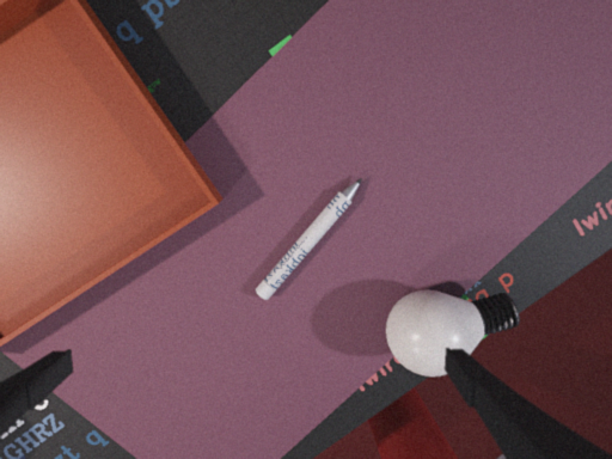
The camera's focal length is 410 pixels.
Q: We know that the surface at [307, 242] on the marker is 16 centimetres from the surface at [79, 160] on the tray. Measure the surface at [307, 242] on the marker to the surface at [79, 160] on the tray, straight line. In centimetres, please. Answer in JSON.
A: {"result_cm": 16}
